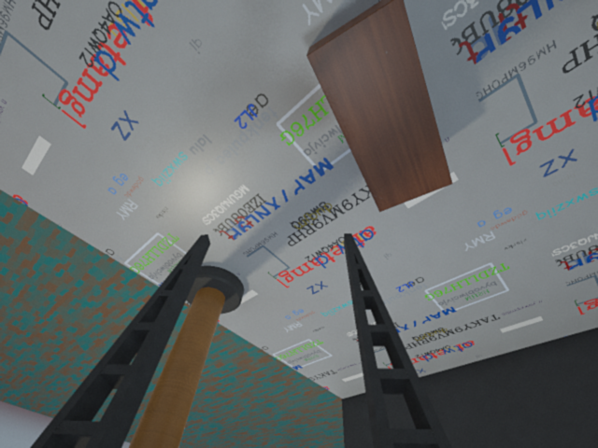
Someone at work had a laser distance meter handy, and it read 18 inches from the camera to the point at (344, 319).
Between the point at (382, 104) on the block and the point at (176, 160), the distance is 8.7 inches.
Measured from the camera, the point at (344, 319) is 18 inches away.
